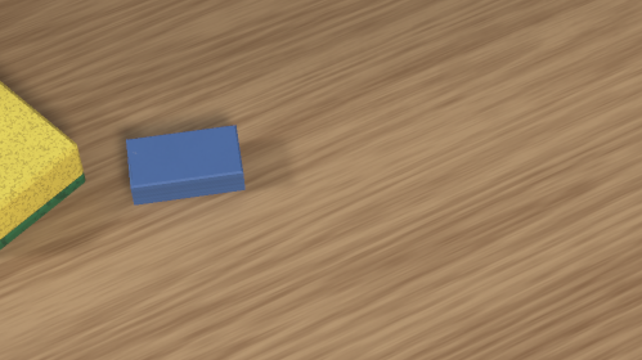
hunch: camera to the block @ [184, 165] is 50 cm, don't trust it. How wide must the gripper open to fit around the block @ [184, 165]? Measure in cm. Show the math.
Depth ~ 71.6 cm
Opposite edges: (180, 133), (189, 197)
Span in the image = sqrt((189 - 180)**2 + (197 - 133)**2) = 65 px
Focal length ~ 1560 px
Actual span = depth * span in the image / focal length = 71.6 * 65 / 1560 = 3.0 cm
